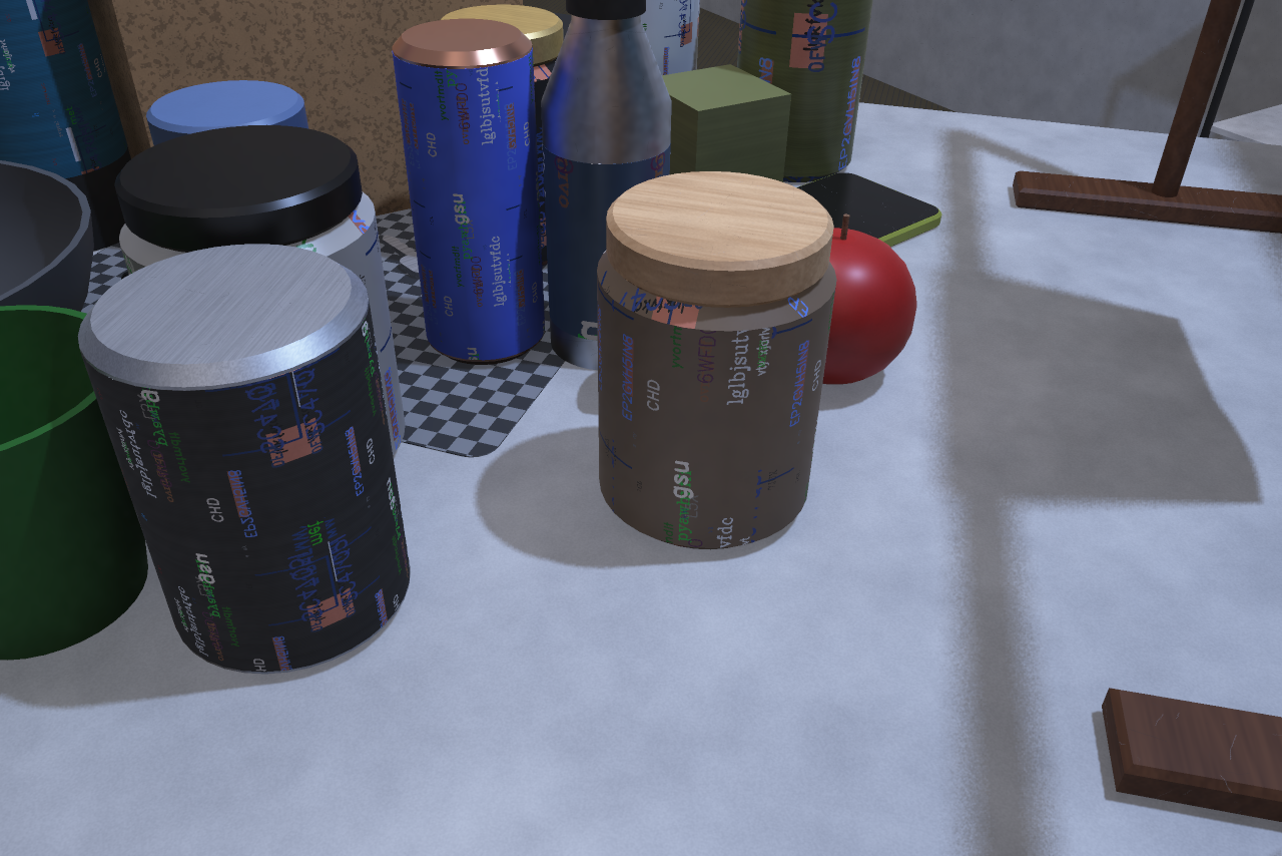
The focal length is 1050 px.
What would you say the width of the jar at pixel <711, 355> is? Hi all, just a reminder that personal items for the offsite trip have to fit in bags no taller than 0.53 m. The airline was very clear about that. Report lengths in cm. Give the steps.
Depth ~ 33.9 cm
Edge pixels: (598, 360), (825, 360)
Apparent span = 825 - 598 = 227 px
Physical span = depth * apparent span / focal length = 33.9 * 227 / 1050 = 7.3 cm
